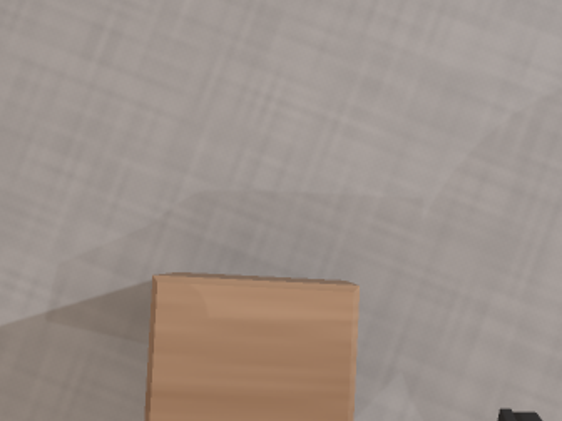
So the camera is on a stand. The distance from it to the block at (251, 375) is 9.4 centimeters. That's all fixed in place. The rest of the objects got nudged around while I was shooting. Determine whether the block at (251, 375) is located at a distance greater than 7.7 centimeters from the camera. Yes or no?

yes

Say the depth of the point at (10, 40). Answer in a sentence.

That's 12.2 centimeters.

